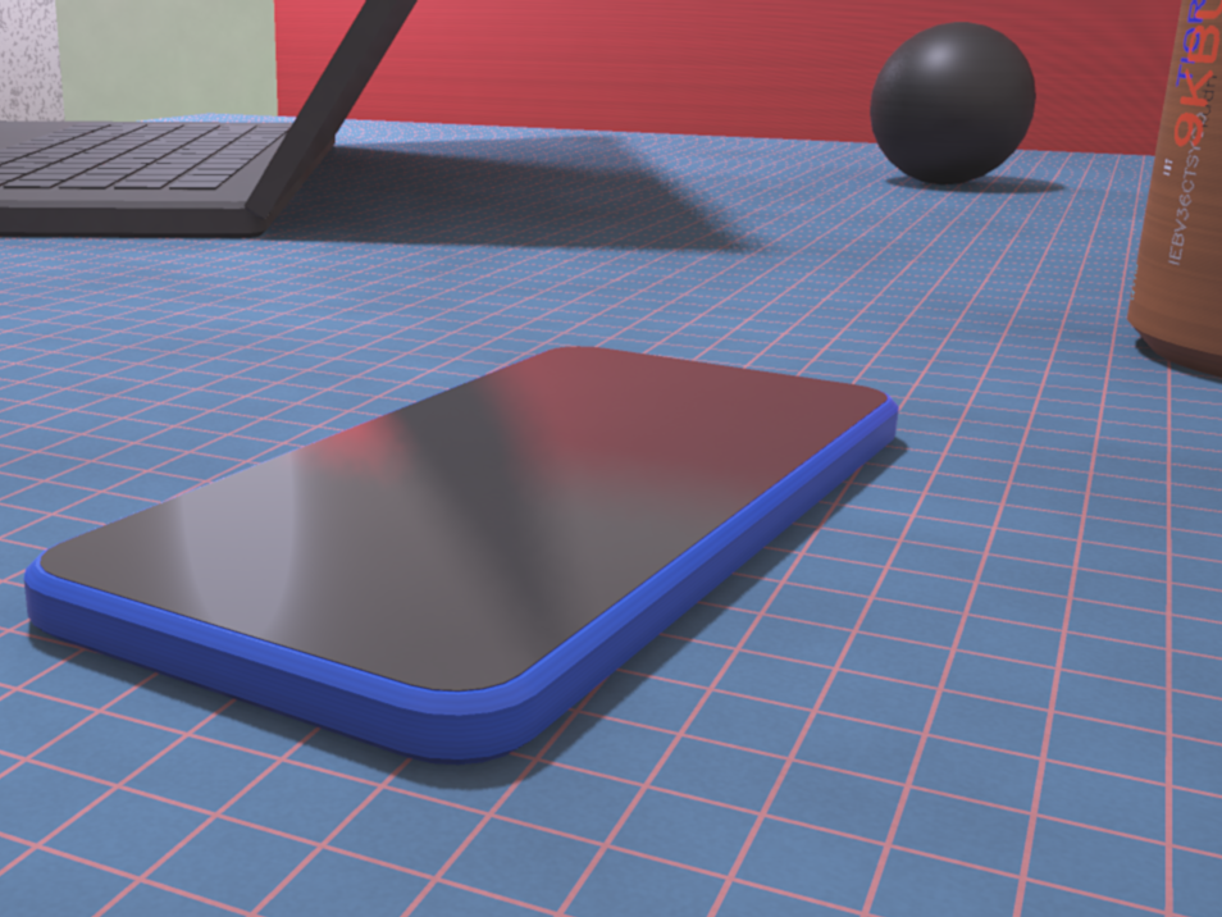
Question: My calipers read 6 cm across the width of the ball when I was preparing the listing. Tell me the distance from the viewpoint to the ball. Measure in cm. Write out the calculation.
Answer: Actual span = 6.0 cm (given)
Endpoints: (871, 103), (1034, 103)
Span in the image = 1034 - 871 = 163 px
Focal length ≈ 1400 px
Depth = focal length · actual span / span in the image = 1400 · 6.0 / 163 = 51.5 cm
